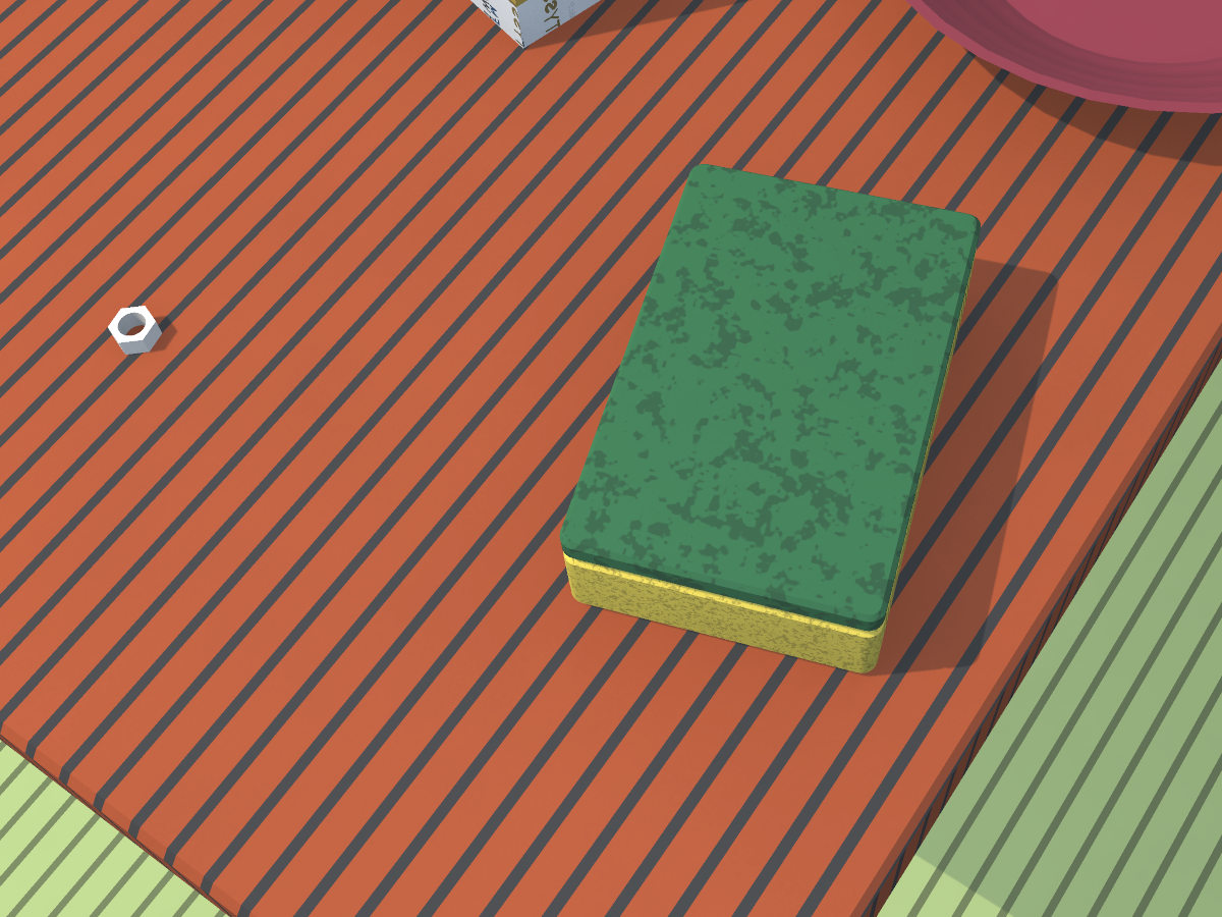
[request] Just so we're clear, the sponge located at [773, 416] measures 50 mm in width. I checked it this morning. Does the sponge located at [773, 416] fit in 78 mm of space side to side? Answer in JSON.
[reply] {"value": true}
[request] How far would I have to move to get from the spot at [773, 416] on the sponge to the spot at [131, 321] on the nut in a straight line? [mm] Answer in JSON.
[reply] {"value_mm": 122}
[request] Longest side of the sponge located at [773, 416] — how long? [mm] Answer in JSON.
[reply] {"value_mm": 79}
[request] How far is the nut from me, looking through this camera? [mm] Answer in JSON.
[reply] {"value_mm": 295}
